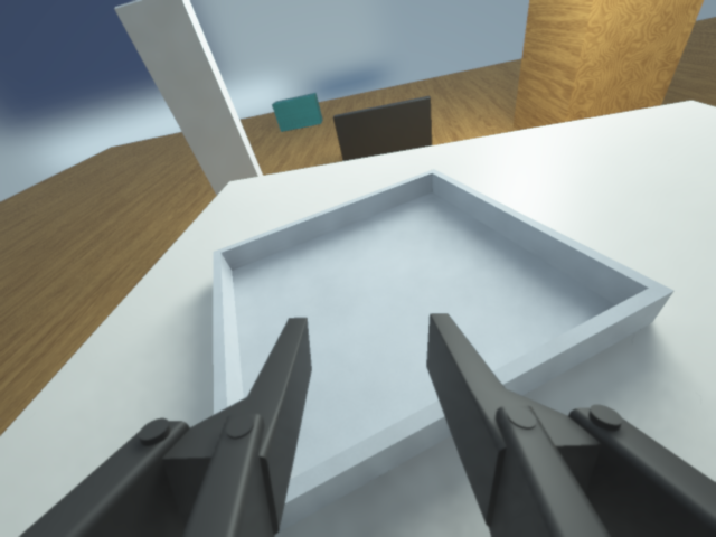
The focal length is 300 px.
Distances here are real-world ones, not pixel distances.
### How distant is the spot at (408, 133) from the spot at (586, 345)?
Around 195.9 centimeters

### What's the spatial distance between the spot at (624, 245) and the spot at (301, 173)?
Around 33.9 centimeters

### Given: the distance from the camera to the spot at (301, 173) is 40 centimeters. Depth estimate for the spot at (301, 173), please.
40 centimeters

